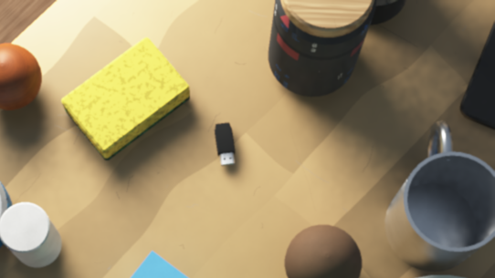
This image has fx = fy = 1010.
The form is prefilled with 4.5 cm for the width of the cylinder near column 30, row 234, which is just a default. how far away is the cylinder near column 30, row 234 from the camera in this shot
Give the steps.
Actual size ≈ 3.8 cm
Endpoints: (13, 252), (47, 217)
Size in pixels = sqrt((47 - 13)^2 + (252 - 217)^2) = 49 px
Depth = focal length * actual size / size in pixels = 1010 * 3.8 / 49 = 78.3 cm
